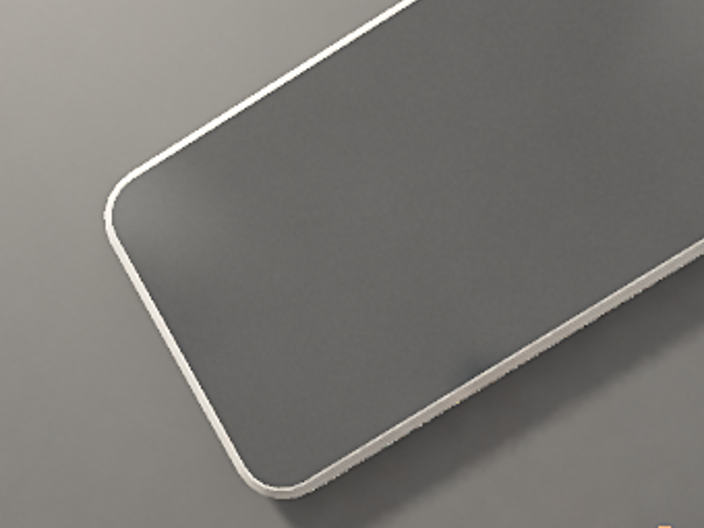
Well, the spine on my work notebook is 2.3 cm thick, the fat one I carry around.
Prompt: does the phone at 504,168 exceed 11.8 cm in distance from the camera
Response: yes

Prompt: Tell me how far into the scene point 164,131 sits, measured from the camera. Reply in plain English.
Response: It's 18.7 cm away.

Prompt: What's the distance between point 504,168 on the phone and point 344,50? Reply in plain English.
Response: Approximately 3.7 cm.

